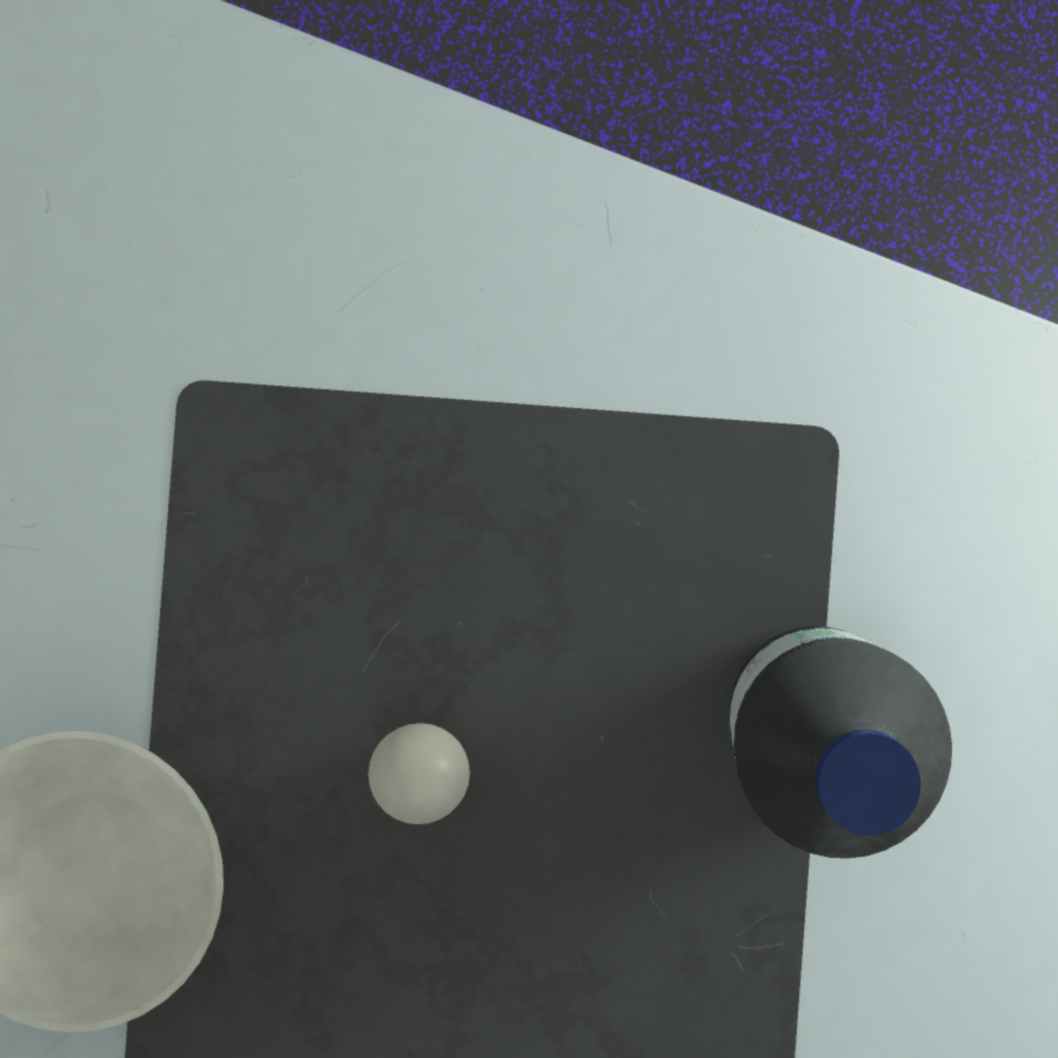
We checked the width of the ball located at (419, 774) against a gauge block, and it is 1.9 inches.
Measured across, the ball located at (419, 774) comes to 1.9 inches.
